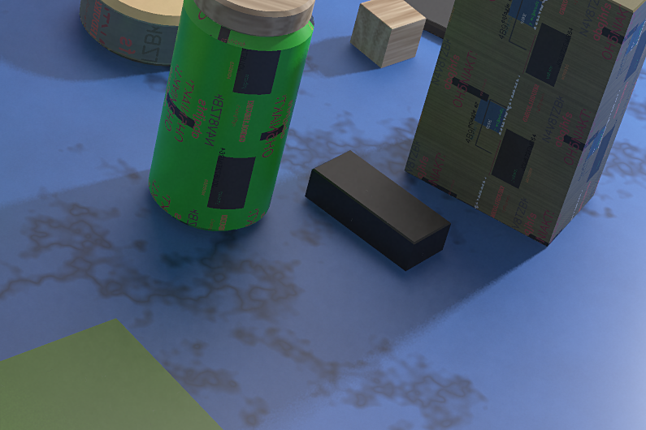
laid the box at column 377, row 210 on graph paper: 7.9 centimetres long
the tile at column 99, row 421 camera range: 92.7 centimetres
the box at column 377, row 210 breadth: 3.6 centimetres
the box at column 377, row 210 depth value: 107.6 centimetres
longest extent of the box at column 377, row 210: 7.9 centimetres
